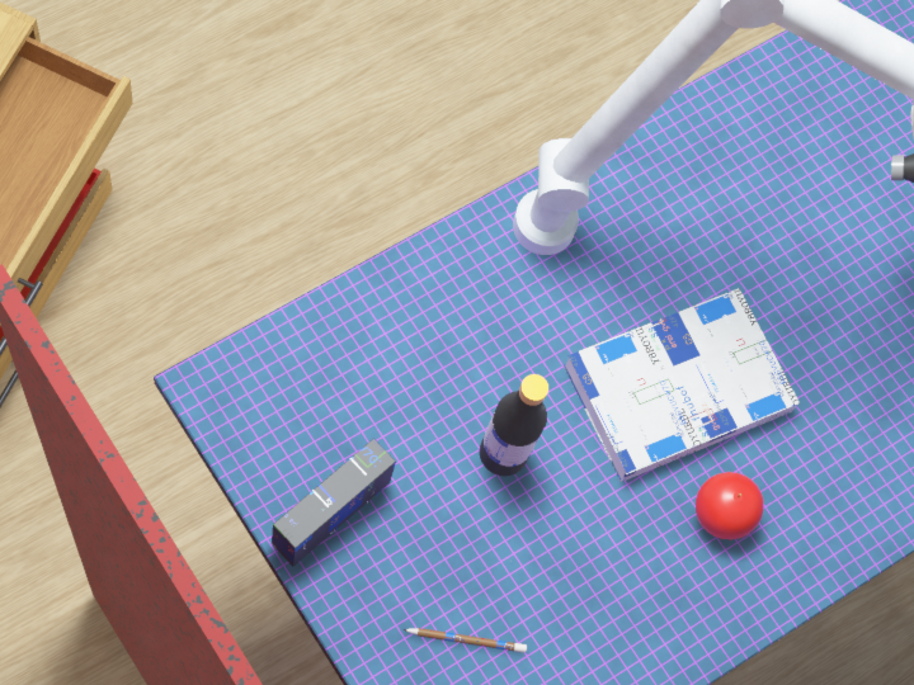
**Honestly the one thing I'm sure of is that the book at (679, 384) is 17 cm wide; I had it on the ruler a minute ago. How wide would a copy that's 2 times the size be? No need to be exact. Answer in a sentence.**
That would be 34 cm.

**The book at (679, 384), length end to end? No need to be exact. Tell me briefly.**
25 cm.

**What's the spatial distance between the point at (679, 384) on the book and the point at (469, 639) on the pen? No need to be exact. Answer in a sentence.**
It comes to 41 cm.

